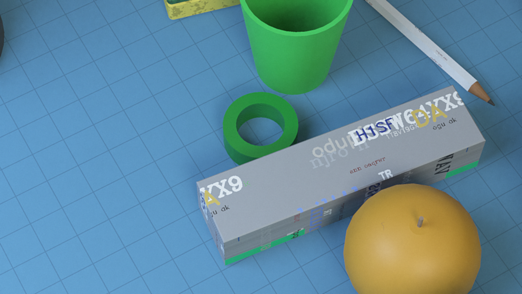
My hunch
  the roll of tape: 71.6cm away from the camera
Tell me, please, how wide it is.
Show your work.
Distance ≈ 78.4 cm
Edges: (223, 137), (294, 110)
Size in pixels = √((294 − 223)² + (137 − 110)²) = 76 px
Focal length ≈ 1200 px
Physical size = distance × size in pixels / focal length = 78.4 × 76 / 1200 = 5.0 cm
